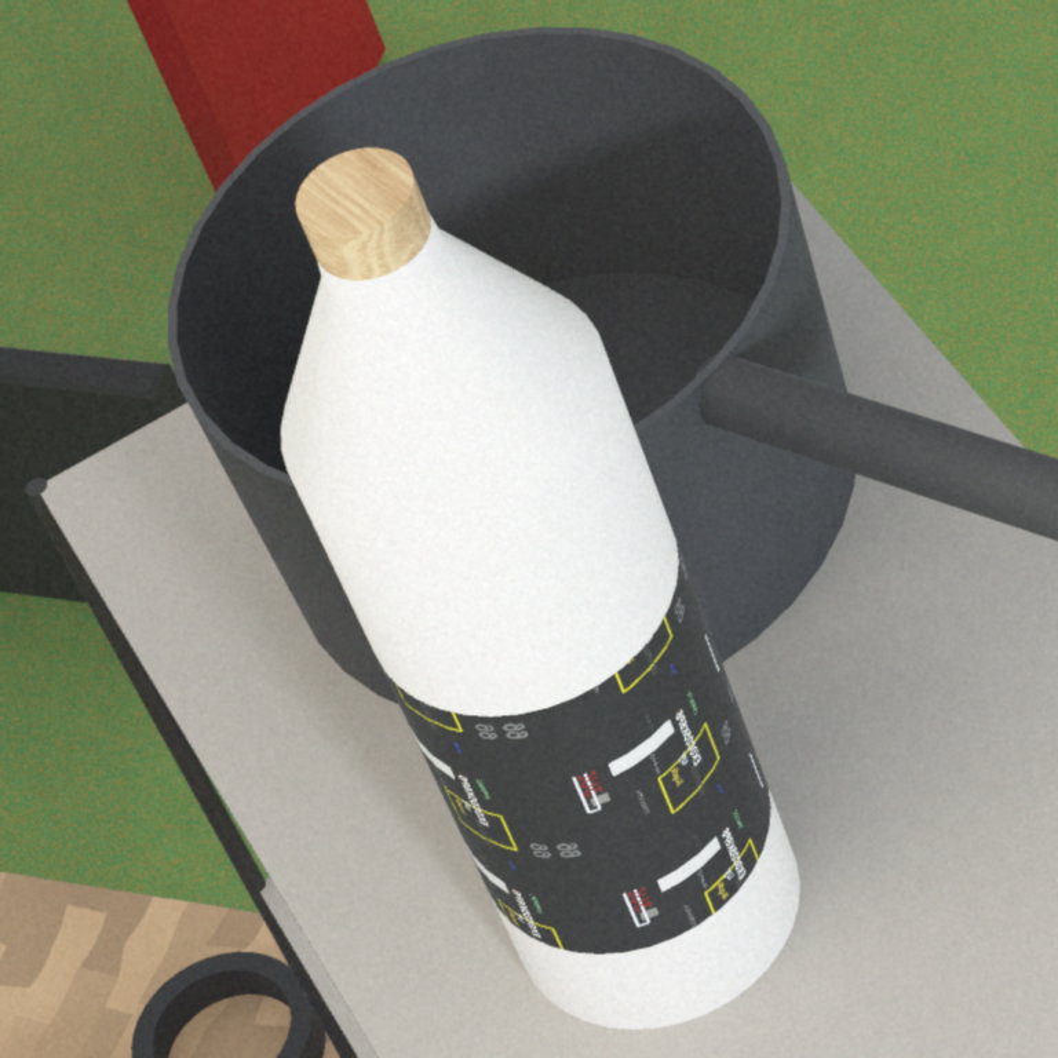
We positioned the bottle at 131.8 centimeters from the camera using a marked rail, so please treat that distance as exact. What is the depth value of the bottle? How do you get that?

Distance = 131.8 cm (from the question)
Answer: 131.8 cm
